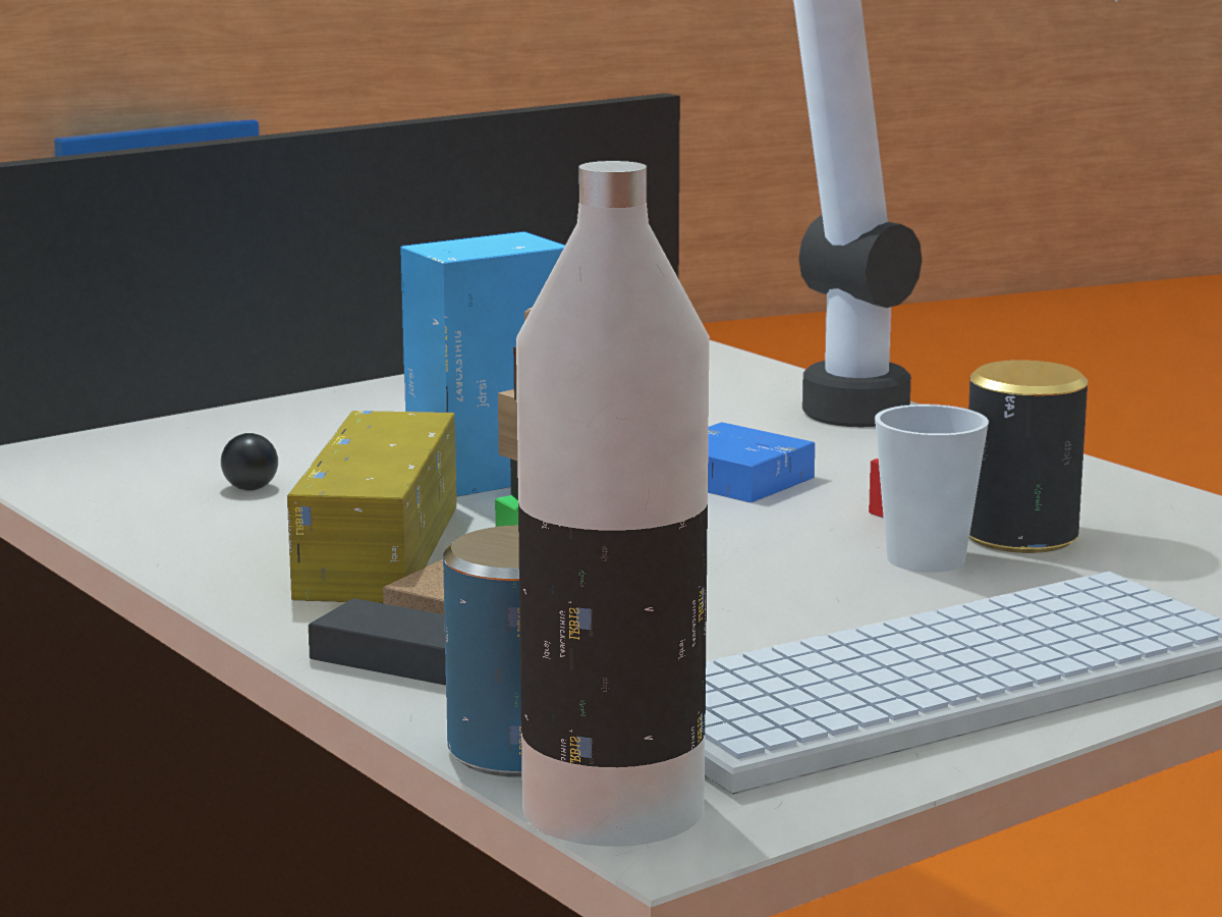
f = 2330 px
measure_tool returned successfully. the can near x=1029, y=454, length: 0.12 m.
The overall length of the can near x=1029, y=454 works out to 0.12 m.
